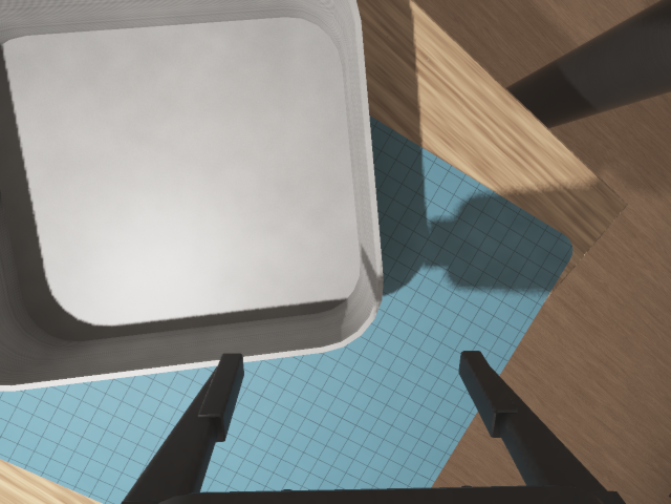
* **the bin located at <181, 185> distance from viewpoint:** 0.253 m.
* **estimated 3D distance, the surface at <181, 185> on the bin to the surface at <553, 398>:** 1.396 m.
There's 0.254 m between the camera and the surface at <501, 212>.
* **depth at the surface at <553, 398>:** 1.208 m.
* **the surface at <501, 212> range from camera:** 0.254 m.
